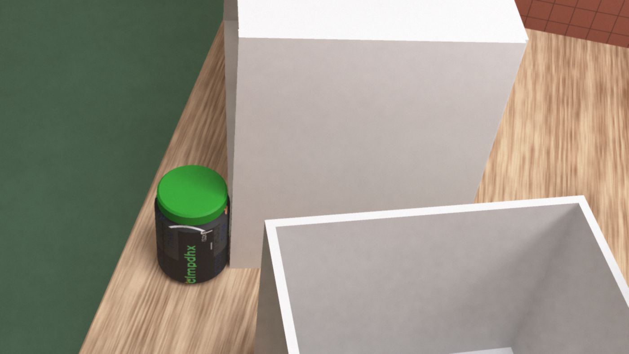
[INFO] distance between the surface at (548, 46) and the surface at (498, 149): 22 cm
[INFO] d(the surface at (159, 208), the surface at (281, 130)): 15 cm
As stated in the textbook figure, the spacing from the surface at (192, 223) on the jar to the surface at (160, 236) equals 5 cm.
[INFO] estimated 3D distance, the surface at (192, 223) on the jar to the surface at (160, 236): 5 cm
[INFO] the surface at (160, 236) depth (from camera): 88 cm
